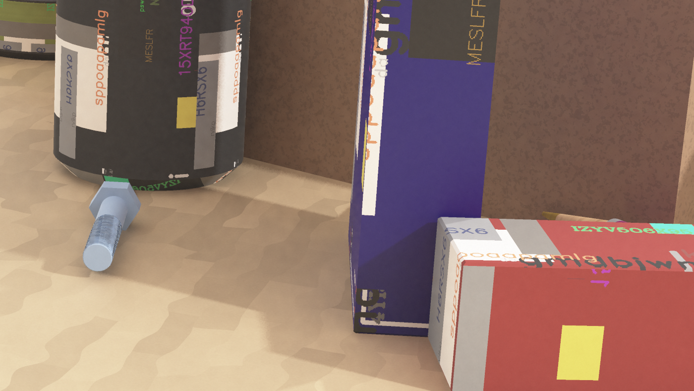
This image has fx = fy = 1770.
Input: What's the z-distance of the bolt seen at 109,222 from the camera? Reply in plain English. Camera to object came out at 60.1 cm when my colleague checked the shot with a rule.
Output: That's 60.1 cm.
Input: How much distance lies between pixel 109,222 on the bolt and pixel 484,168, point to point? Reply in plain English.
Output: It comes to 14 cm.
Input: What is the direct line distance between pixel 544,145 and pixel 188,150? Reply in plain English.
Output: Straight line: 13.6 cm.
